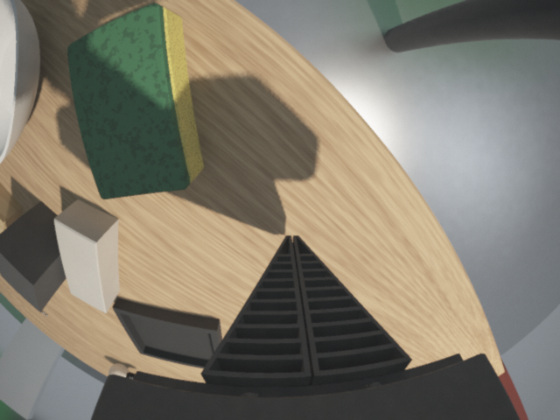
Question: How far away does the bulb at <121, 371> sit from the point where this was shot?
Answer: 262 mm

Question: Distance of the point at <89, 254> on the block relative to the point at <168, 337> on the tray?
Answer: 137 mm

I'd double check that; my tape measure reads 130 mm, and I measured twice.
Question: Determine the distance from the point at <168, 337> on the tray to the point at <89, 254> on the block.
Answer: 130 mm

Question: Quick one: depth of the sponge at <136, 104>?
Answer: 80 mm

